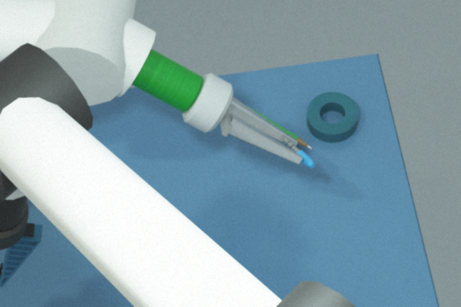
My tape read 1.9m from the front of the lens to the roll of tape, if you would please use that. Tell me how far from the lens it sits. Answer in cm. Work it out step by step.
Depth = 190.0 cm, as given
So the depth is 190.0 cm.
